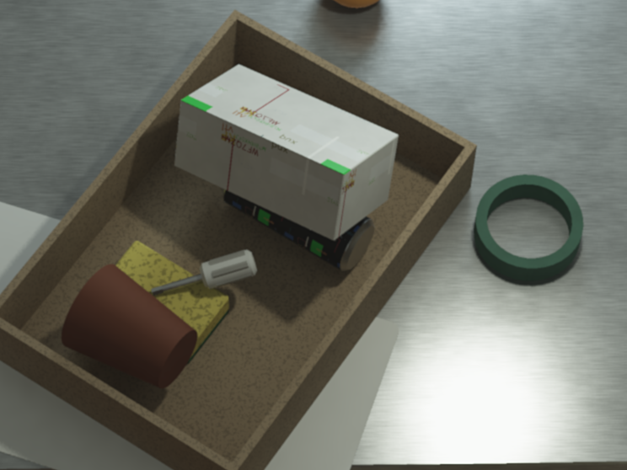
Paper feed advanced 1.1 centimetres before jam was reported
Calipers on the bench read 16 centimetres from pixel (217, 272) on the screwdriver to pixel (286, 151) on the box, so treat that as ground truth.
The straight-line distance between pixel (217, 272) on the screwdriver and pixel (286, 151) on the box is 16 centimetres.
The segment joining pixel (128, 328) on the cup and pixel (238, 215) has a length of 26 centimetres.
